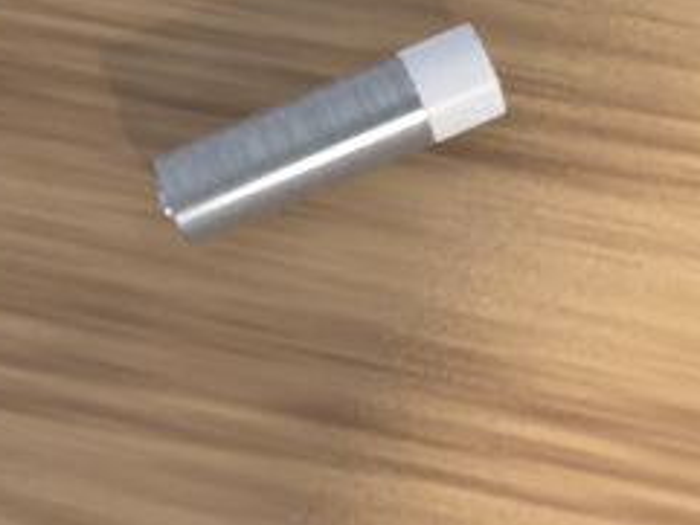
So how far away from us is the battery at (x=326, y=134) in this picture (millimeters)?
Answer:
223
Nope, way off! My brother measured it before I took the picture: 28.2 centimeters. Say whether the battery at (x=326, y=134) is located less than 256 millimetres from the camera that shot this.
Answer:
no
